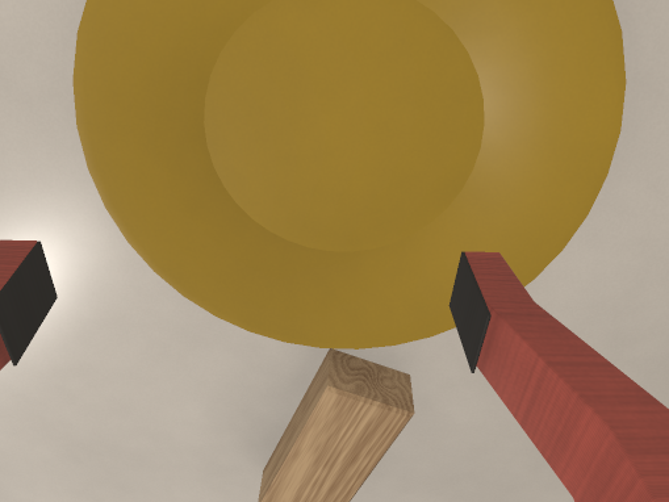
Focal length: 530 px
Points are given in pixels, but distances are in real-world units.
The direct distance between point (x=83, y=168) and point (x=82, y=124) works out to 2.9 cm.
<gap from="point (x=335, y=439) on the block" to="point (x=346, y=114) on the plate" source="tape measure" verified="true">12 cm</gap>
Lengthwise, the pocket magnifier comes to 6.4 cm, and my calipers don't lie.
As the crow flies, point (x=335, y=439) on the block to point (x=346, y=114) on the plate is 12 cm.
